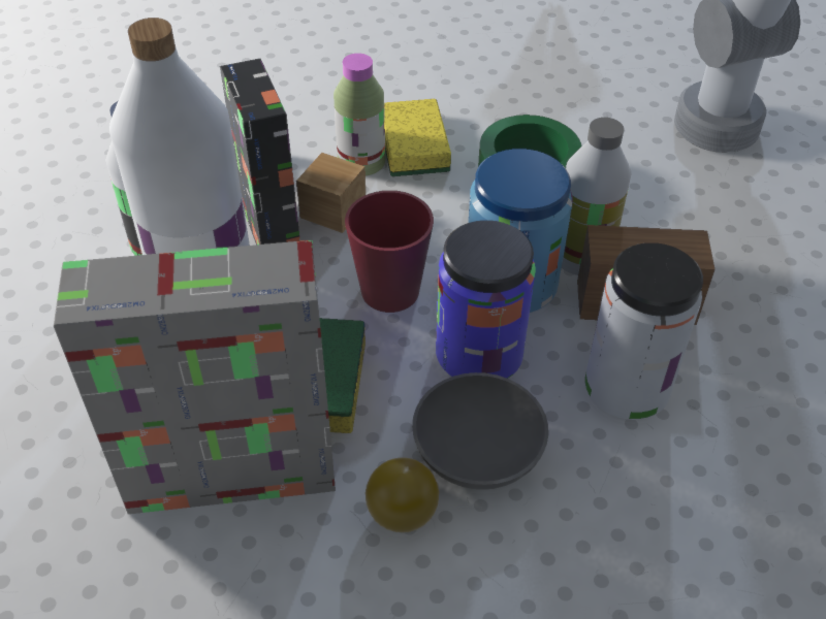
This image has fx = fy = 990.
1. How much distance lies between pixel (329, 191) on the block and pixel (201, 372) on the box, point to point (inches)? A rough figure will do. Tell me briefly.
Looks like 14 inches.
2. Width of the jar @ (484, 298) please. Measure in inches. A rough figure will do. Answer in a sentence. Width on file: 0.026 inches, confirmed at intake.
It looks closer to 3 inches, so I'd double-check that 0.026 inches.
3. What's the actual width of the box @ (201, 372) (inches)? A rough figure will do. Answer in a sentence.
I'd say 6 inches.
